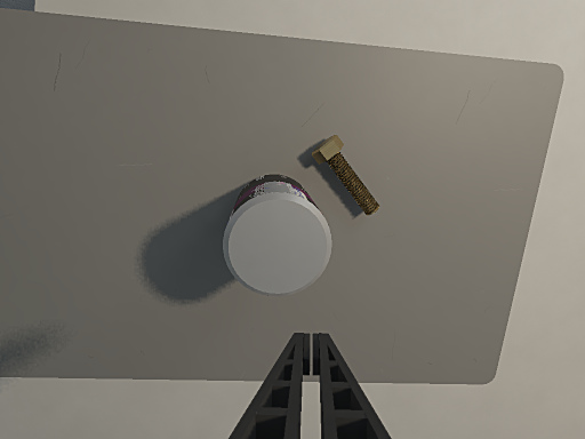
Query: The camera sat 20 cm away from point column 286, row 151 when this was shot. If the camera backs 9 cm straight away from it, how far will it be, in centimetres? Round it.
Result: 29 cm.
